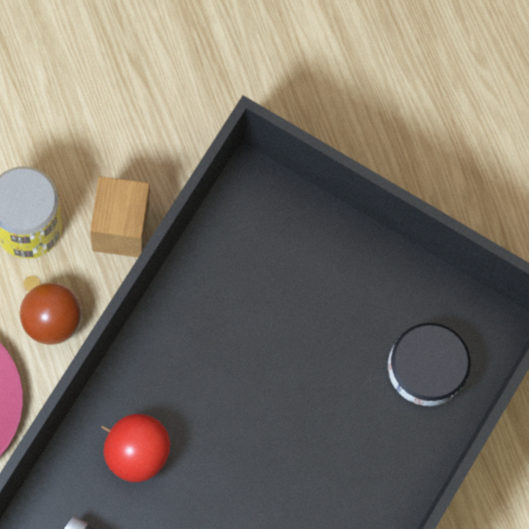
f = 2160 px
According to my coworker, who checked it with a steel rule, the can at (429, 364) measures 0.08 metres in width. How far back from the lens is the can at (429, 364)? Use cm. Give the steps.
True span = 8.0 cm (as stated)
Opposite edges: (396, 342), (462, 386)
Span in the image = sqrt((462 - 396)^2 + (386 - 342)^2) = 79 px
Depth = focal length * true span / span in the image = 2160 * 8.0 / 79 = 218.7 cm
